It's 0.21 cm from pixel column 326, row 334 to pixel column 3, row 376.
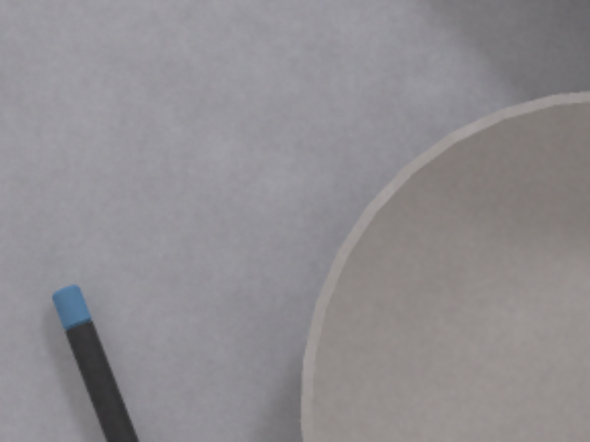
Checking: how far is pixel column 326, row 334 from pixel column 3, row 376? That 0.21 cm doesn't fit this picture. I'd estimate 9.7 cm.
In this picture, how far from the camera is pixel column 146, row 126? About 31.9 cm.
